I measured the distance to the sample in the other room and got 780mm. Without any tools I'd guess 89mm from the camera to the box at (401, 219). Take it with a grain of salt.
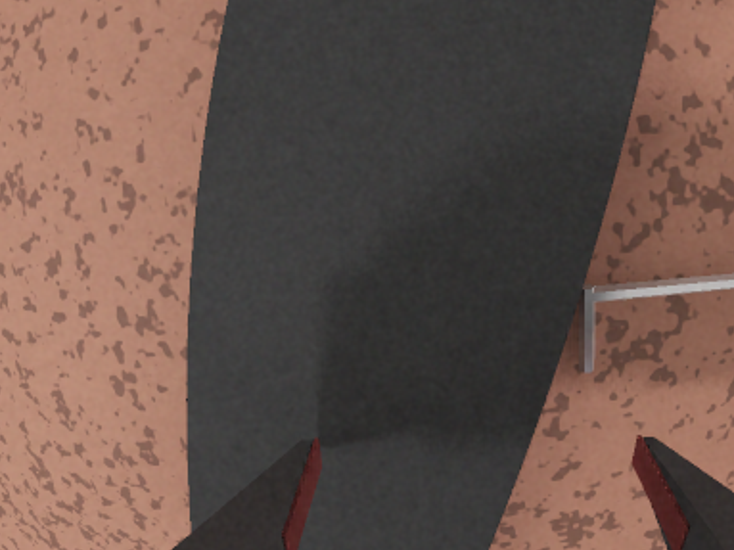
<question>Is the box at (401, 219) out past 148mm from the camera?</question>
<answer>no</answer>
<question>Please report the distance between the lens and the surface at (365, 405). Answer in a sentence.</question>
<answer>The surface at (365, 405) sits about 124mm away.</answer>
